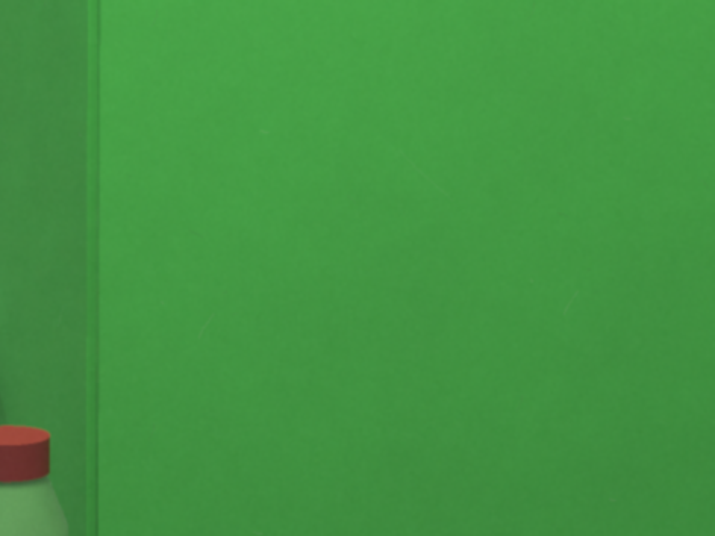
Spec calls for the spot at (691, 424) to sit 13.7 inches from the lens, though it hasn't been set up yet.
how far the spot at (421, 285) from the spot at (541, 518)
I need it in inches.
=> 4.3
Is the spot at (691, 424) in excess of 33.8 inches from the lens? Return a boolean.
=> True
